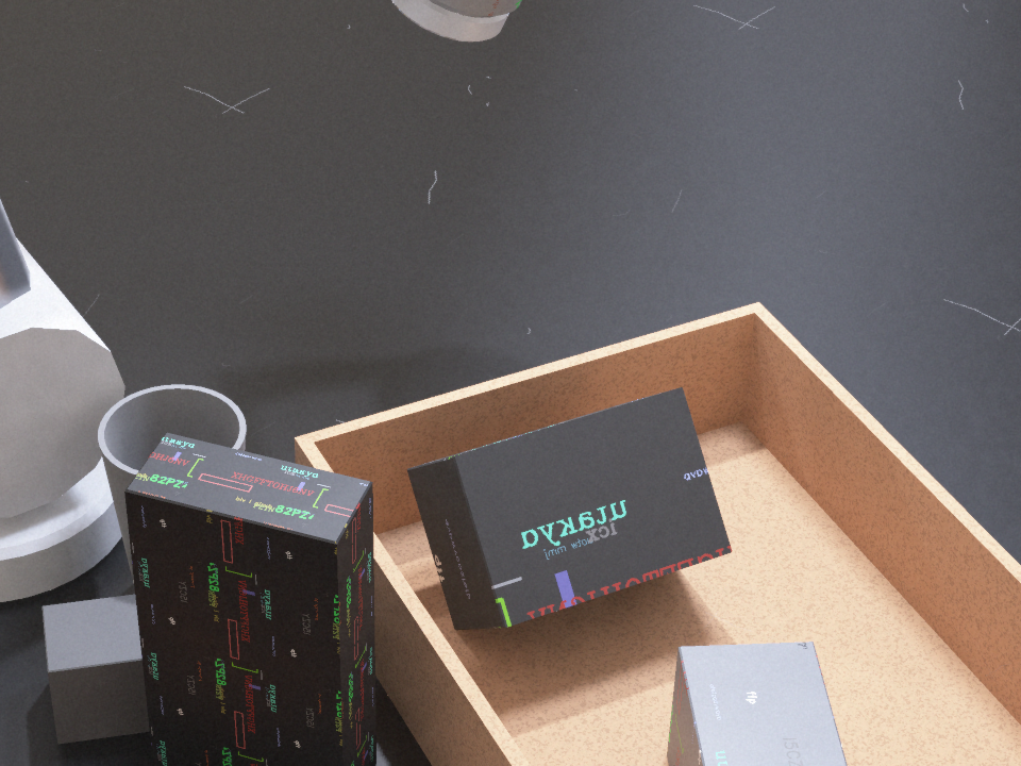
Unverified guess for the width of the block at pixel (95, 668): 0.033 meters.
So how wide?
~0.042 meters

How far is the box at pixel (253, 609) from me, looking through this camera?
~0.911 meters

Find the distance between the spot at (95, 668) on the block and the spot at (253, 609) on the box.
~0.114 meters

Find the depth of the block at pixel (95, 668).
~0.989 meters

